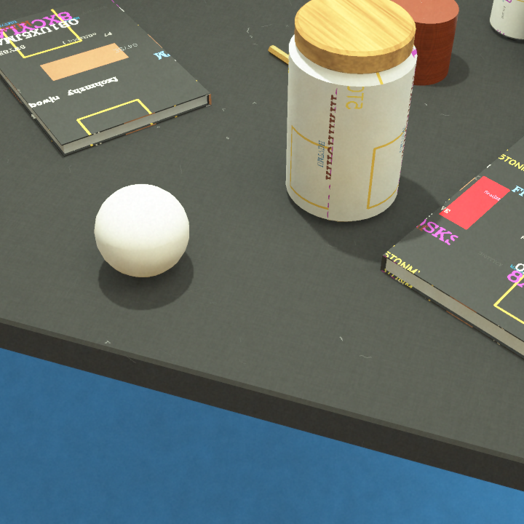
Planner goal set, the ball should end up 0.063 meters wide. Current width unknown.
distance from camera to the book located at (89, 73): 0.665 meters
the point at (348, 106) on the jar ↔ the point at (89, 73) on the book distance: 0.26 meters
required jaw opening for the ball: 0.054 meters
